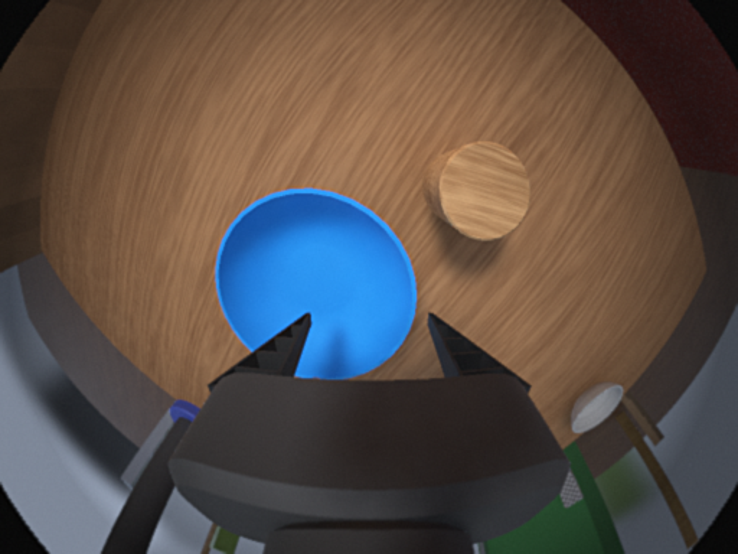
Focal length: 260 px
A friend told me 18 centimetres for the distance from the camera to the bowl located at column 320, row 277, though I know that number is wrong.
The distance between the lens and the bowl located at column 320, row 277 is 21 centimetres.
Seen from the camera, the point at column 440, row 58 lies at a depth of 15 centimetres.
